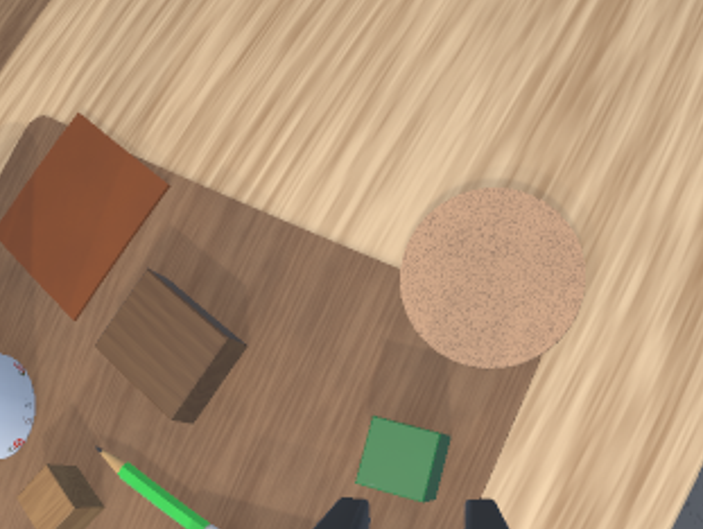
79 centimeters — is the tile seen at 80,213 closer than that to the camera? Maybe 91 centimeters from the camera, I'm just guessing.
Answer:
Yes
